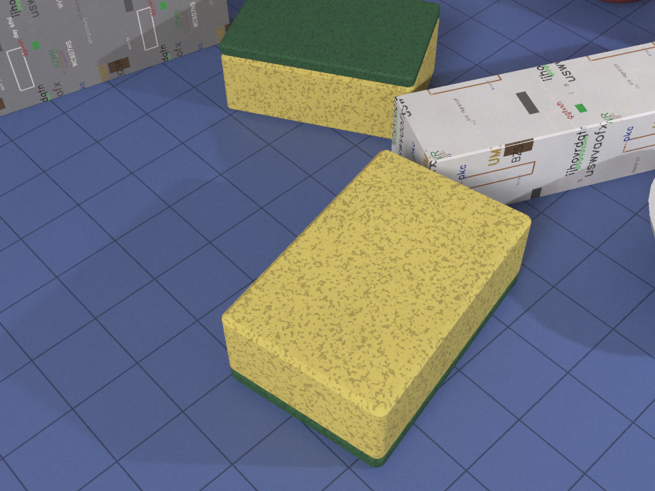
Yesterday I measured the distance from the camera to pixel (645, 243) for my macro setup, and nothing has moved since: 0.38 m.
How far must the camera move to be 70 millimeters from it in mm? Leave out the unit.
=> 310
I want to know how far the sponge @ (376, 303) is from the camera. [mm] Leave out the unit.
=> 312
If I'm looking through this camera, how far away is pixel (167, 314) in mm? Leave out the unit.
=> 359
